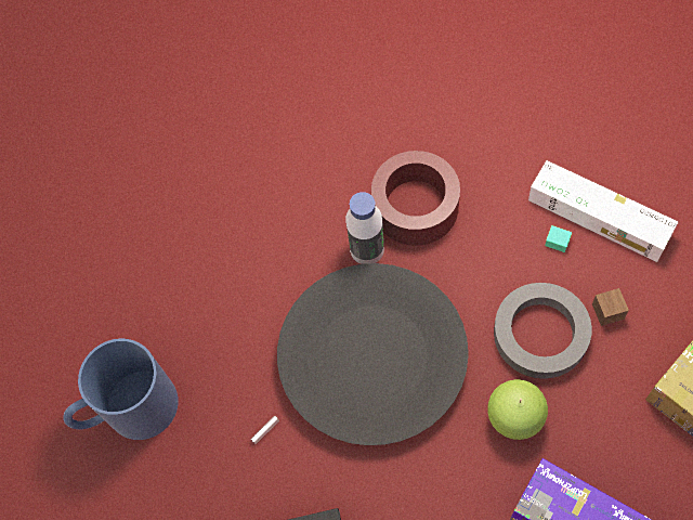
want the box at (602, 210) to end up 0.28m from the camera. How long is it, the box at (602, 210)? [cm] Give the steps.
Depth ≈ 126.2 cm
Edge pixels: (535, 180), (667, 241)
Span in pixels = √((667 − 535)² + (241 − 180)²) = 145 px
Focal length ≈ 1020 px
True span = depth × span in pixels ÷ focal length = 126.2 × 145 ÷ 1020 = 17.9 cm
